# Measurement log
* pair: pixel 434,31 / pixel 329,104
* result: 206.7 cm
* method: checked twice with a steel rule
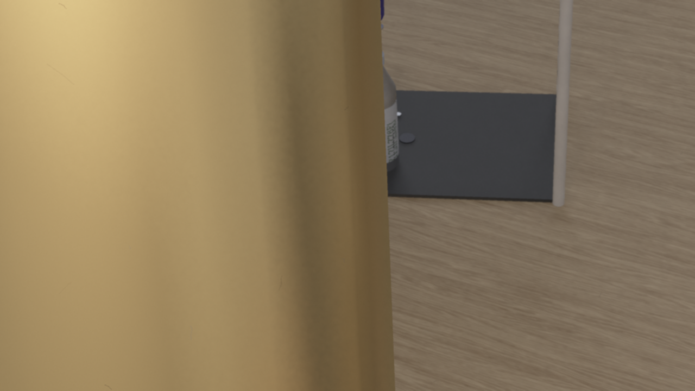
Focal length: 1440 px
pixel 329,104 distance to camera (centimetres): 21.4
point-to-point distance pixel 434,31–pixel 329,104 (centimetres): 206.7
